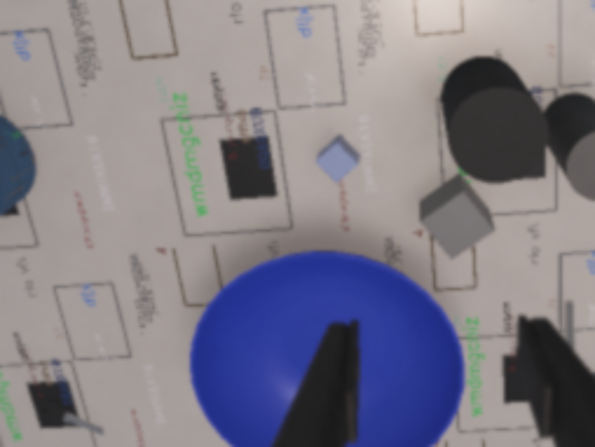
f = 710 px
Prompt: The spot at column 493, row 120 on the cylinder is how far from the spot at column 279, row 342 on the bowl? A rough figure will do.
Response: ~26 cm

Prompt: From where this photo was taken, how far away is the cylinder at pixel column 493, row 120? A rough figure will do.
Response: ~36 cm

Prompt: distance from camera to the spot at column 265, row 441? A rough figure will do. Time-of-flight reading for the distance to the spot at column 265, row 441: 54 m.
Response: I think there's been a mix-up: it looks like 54 cm, not 54 m.

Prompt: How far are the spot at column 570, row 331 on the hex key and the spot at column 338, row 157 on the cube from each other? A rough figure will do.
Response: ~22 cm

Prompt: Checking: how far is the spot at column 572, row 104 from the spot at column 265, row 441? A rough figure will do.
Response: ~33 cm

